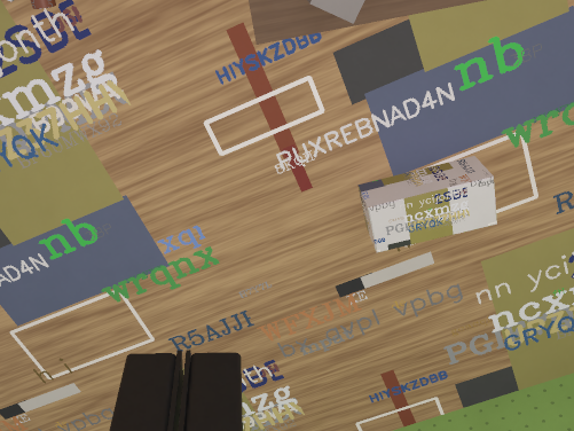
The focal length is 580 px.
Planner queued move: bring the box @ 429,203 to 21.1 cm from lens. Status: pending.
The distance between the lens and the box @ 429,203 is 40.9 cm.
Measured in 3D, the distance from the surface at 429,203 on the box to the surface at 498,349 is 19.6 cm.
